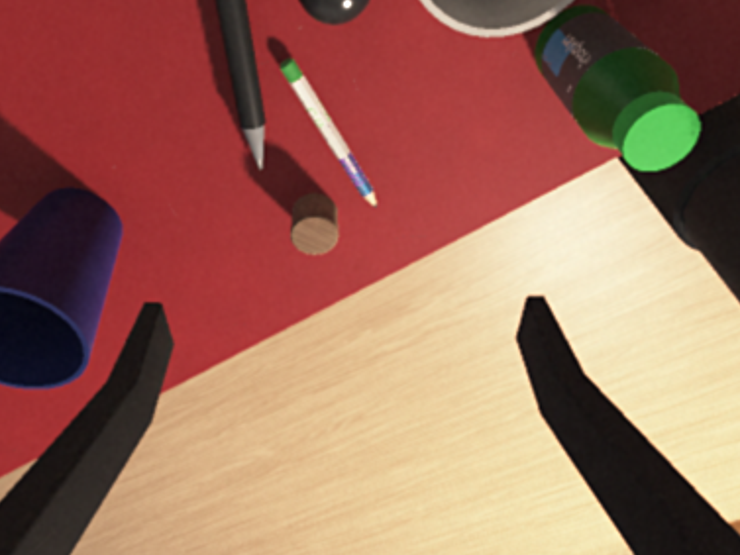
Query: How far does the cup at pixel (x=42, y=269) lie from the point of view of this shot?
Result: 30.3 cm
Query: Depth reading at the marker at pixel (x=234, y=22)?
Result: 30.2 cm
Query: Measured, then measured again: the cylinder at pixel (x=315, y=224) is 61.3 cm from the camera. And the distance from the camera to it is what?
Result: 61.3 cm
